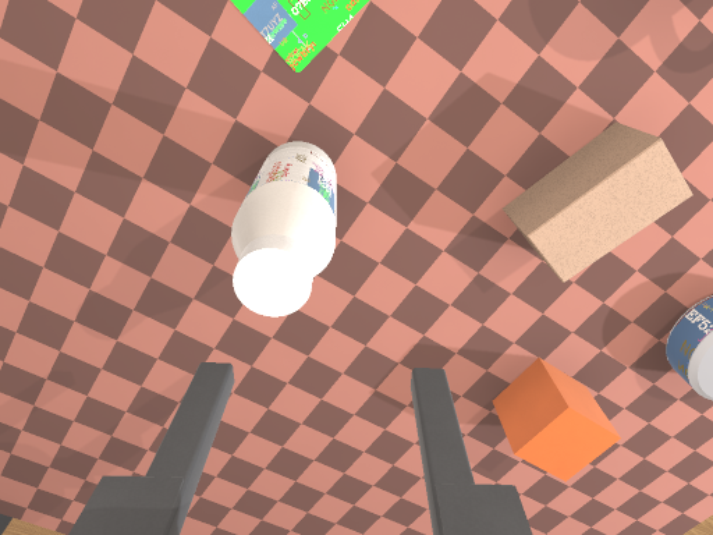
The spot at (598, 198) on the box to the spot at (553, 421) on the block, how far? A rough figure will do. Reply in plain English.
Straight-line distance, the spot at (598, 198) on the box to the spot at (553, 421) on the block: 16 cm.
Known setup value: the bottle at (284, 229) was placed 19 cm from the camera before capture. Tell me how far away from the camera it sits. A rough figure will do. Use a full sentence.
The distance from the camera to the bottle at (284, 229) is 19 cm.
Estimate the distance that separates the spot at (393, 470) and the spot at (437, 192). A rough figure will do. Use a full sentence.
The straight-line distance between the spot at (393, 470) and the spot at (437, 192) is 26 cm.
